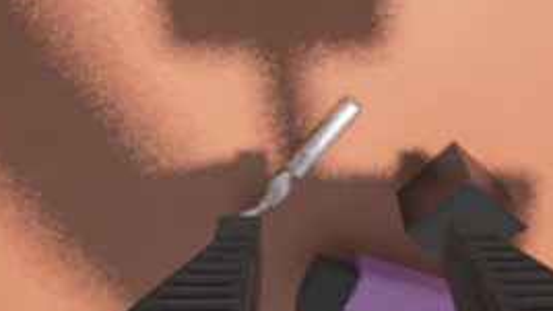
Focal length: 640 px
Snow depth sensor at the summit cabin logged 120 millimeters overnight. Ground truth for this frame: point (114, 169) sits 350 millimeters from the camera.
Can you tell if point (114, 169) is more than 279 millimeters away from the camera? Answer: yes
